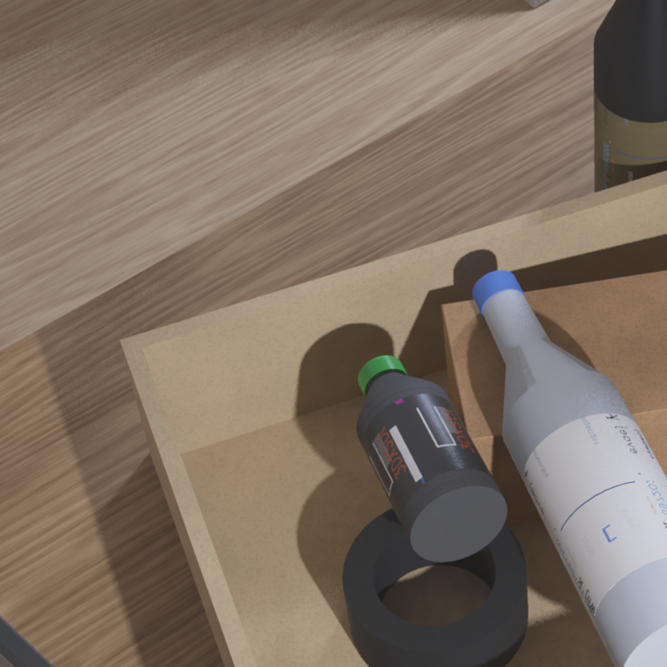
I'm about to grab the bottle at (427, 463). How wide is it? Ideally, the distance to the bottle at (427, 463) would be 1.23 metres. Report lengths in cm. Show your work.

Distance from the camera ≈ 131.9 cm
Edges: (379, 479), (467, 433)
Size in pixels = √((467 - 379)² + (479 - 433)²) = 99 px
Focal length ≈ 2190 px
Physical size = distance from the camera · size in pixels / focal length = 131.9 · 99 / 2190 = 6.0 cm
